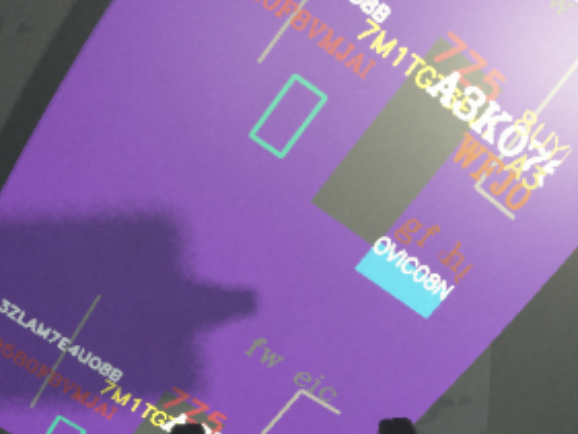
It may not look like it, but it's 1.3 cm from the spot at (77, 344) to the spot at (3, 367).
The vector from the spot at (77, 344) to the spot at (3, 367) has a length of 1.3 cm.
